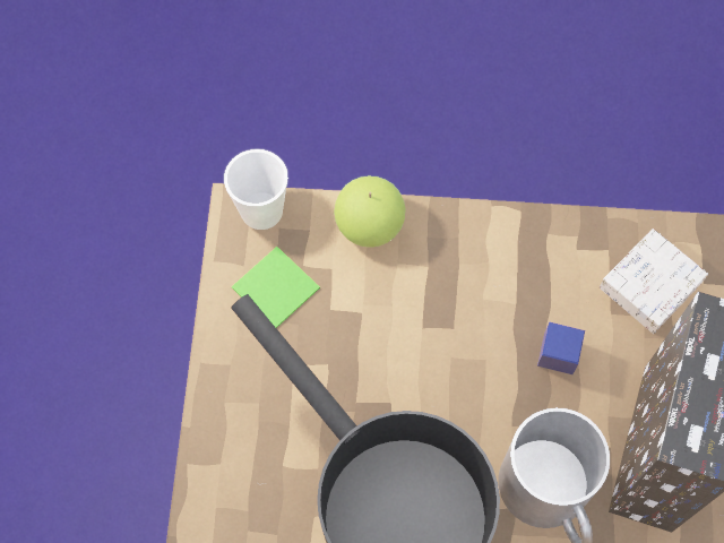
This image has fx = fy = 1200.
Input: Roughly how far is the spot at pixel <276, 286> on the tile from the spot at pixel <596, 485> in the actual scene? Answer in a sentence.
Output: They're about 40.1 cm apart.
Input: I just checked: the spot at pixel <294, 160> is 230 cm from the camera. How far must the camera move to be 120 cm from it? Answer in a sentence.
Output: Going by the figure you gave, it's 110 cm.
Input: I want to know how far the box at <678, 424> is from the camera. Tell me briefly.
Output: 100.3 cm from the camera.
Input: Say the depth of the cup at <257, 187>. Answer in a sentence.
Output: It's 131.3 cm away.
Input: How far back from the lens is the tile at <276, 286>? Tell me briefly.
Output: 128 cm.
